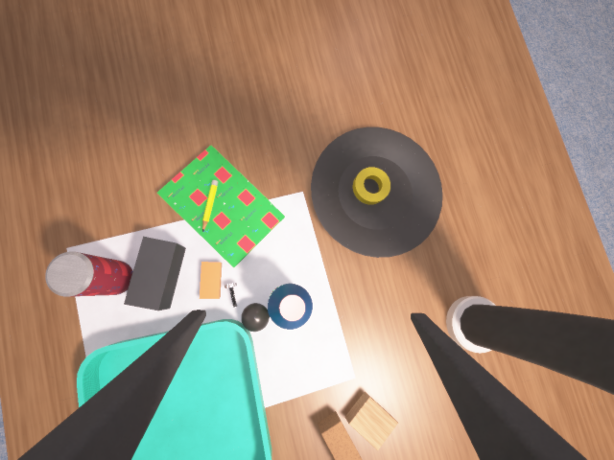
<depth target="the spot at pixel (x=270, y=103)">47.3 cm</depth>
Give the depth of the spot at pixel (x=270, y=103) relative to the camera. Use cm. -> 47.3 cm
